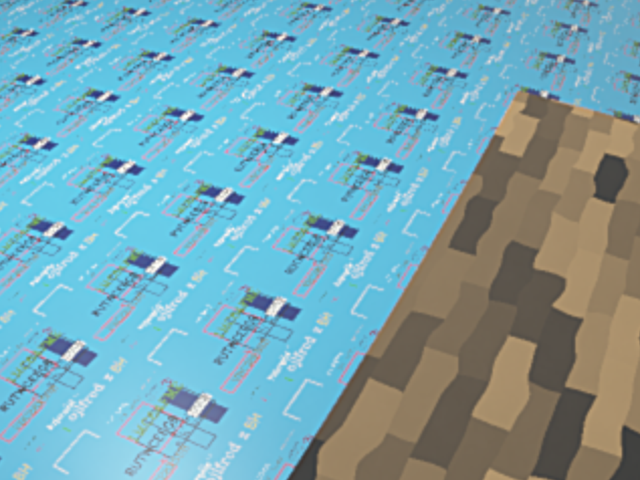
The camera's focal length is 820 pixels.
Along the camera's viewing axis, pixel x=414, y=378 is 27 in out.
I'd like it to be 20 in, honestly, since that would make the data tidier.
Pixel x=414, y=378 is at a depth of 27 in.
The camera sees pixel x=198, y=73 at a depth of 104 in.
